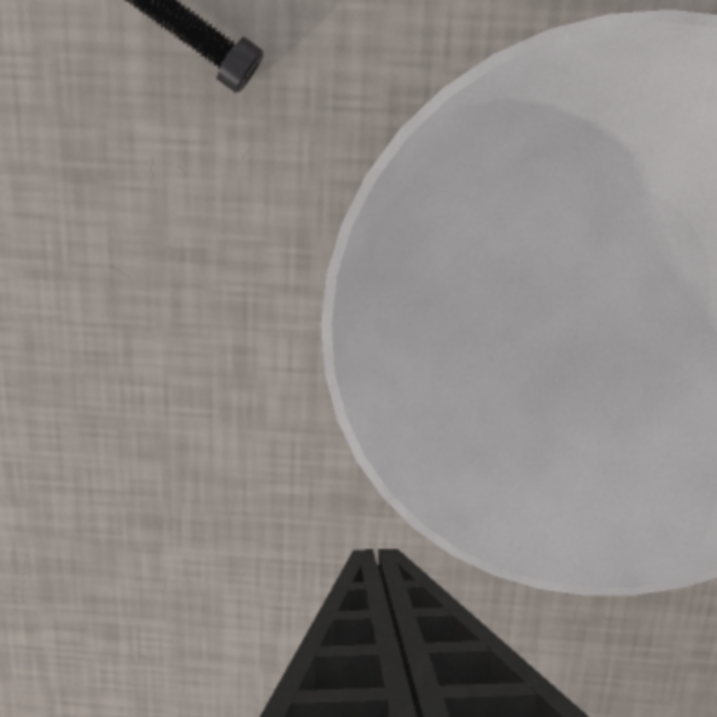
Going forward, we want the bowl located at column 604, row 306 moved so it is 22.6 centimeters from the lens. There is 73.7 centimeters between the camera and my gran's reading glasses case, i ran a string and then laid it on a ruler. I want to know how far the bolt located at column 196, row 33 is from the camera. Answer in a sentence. The bolt located at column 196, row 33 is at a depth of 27.2 centimeters.
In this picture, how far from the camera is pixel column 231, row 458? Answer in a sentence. Seen from the camera, pixel column 231, row 458 lies at a depth of 33.2 centimeters.
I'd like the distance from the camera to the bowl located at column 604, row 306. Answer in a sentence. The depth of the bowl located at column 604, row 306 is 30.2 centimeters.
